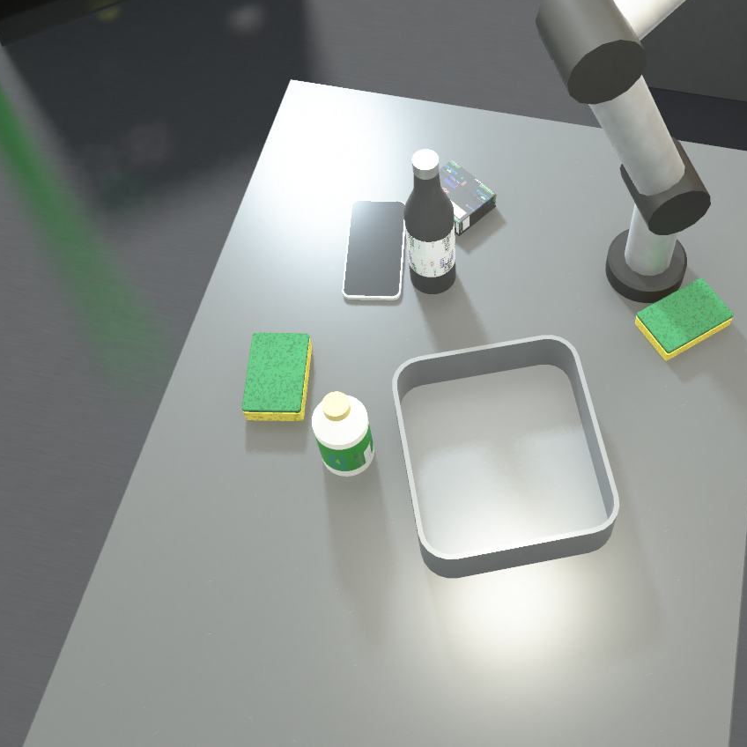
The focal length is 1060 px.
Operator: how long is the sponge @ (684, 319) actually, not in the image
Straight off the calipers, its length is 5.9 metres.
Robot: That 5.9 metres doesn't fit this picture. I'd estimate 0.11 metres.
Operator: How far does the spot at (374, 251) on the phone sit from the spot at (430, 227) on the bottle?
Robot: approx 0.17 metres
